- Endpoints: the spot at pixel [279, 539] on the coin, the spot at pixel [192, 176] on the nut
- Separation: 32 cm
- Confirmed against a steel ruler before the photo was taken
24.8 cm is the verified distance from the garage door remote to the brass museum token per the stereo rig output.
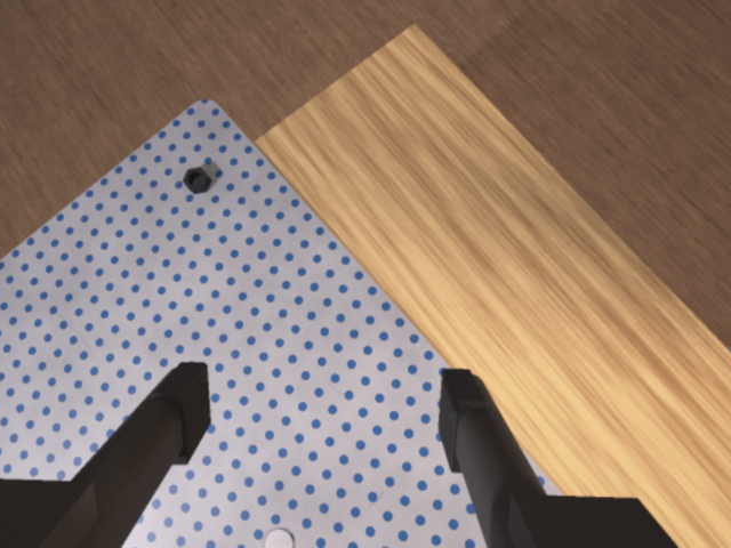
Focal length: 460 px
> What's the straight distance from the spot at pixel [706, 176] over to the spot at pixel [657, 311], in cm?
107.2
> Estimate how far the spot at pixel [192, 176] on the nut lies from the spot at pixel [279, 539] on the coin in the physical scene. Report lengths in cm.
32
